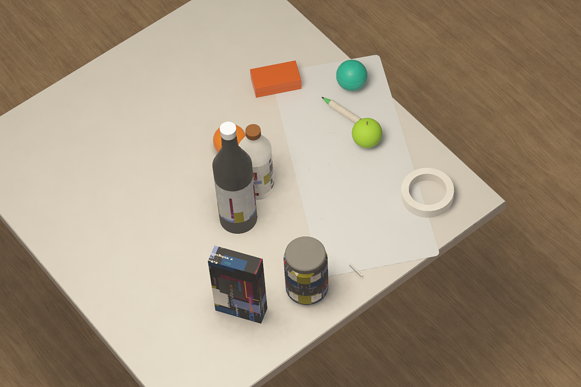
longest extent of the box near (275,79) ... 0.1 metres
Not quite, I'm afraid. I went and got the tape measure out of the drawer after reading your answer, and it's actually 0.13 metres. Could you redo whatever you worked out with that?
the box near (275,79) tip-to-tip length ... 0.13 metres
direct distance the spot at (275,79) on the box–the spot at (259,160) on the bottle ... 0.38 metres
